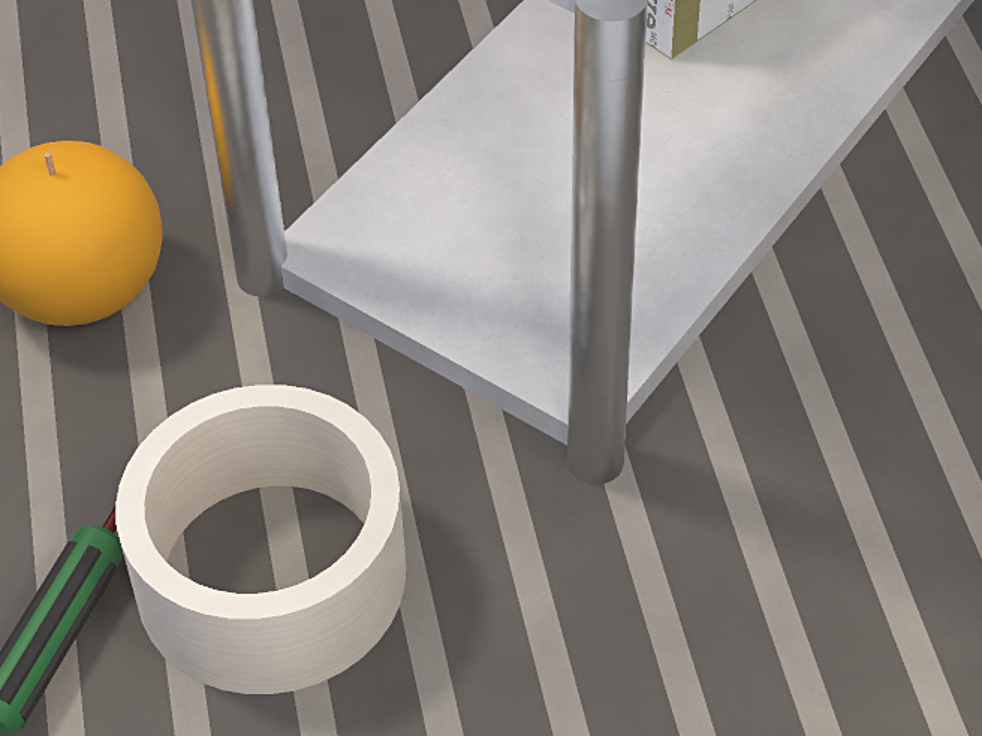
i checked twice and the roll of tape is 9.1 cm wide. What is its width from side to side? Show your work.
Real size: about 9.1 cm (as stated)
There's nothing to calculate: the width is 9.1 cm.
